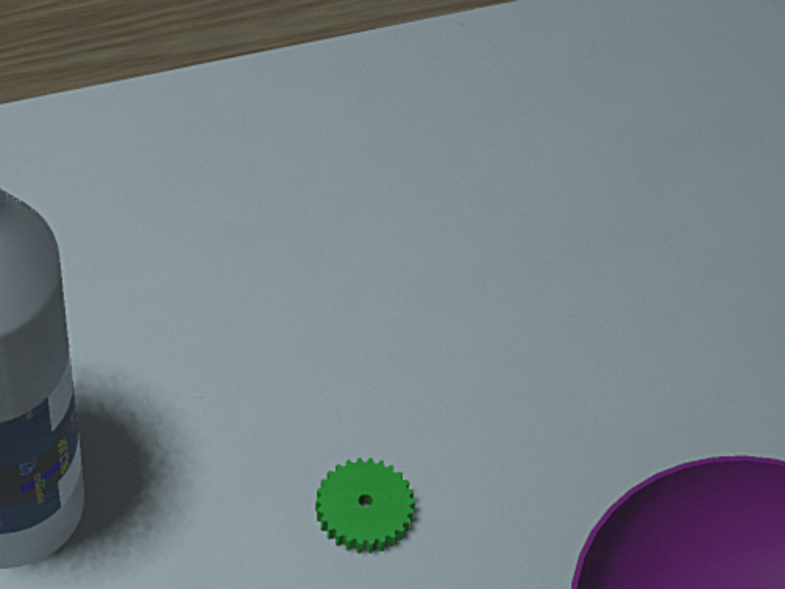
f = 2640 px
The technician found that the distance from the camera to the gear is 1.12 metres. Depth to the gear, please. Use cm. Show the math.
Depth ≈ 112.0 cm (given)
No estimate is needed, so the answer is 112.0 cm.
